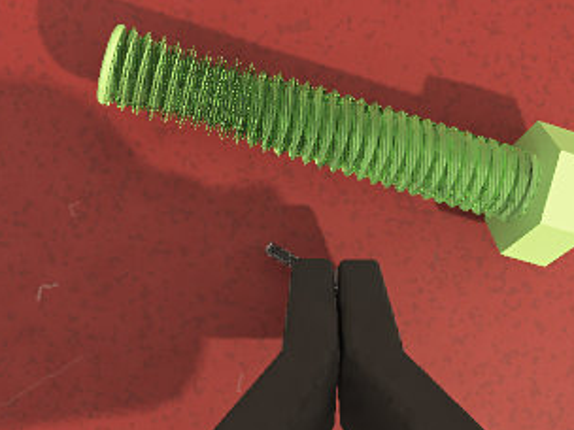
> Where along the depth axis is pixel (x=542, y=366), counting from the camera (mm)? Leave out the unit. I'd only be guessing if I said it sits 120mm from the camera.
162
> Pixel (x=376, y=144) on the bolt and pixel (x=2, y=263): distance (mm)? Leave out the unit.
79
